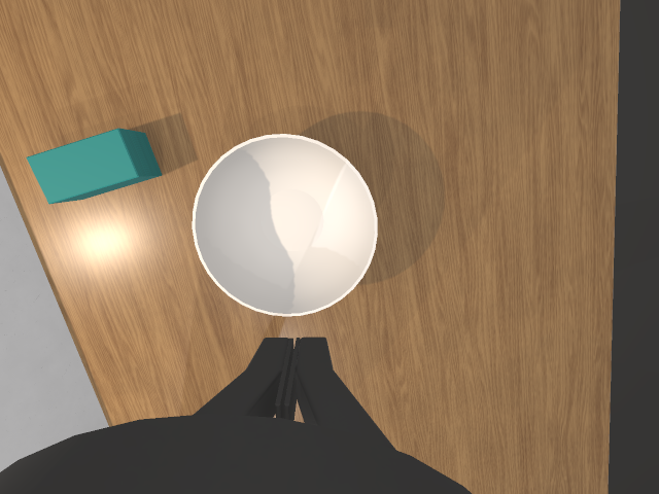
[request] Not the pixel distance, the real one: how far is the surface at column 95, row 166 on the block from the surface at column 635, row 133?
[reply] My estimate is 66.5 inches.
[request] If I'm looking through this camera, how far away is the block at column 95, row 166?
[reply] It's roughly 12.8 inches from the lens.
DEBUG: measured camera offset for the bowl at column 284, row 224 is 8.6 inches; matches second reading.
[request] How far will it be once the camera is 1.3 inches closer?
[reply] It works out to 7.3 inches.
